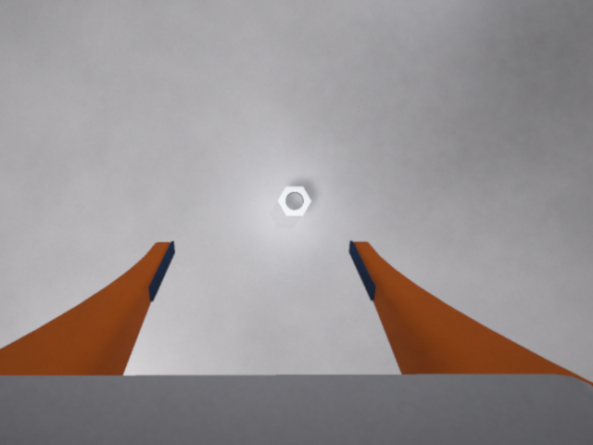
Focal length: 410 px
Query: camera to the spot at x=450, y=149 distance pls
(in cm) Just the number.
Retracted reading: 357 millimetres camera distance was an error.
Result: 23.9
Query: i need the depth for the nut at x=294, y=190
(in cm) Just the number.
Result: 22.7
